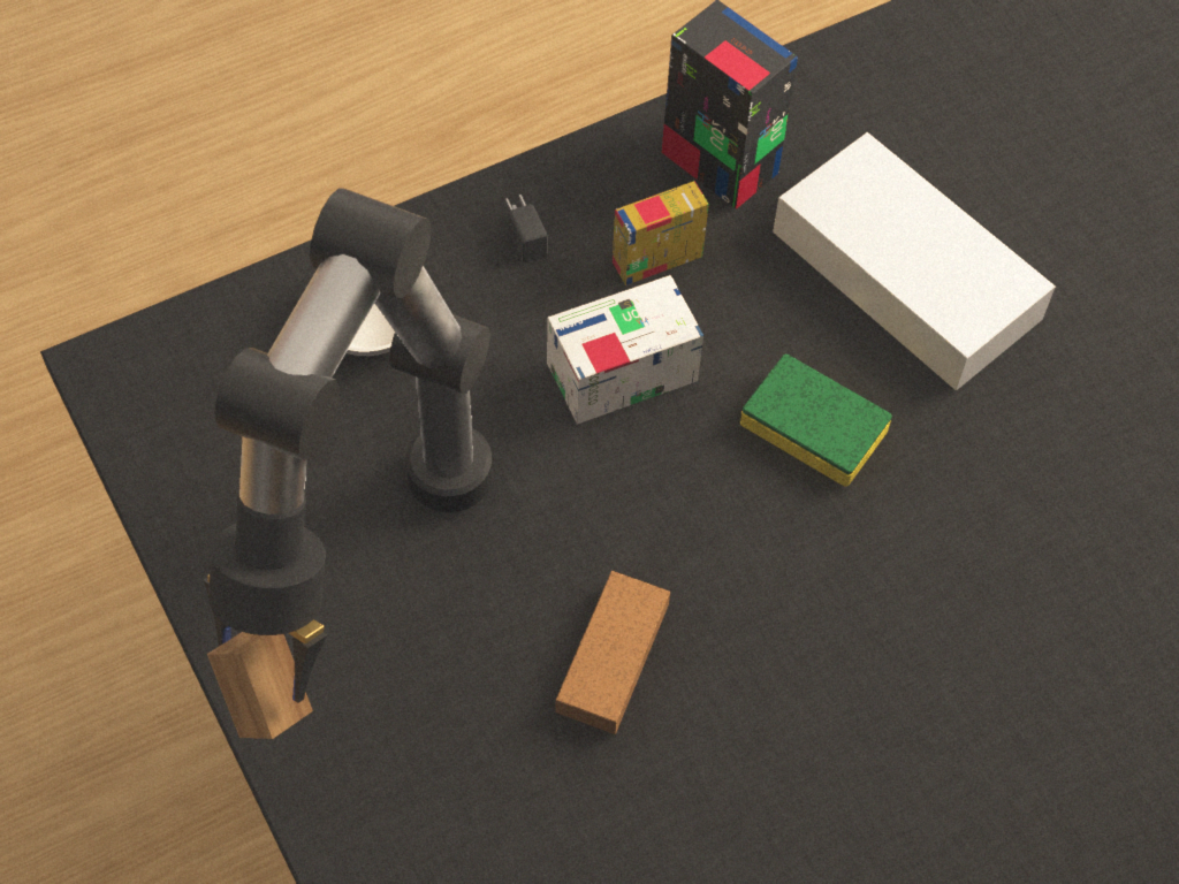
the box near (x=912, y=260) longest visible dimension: 0.23 metres
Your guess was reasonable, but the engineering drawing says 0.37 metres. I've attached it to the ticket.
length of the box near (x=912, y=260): 0.37 metres
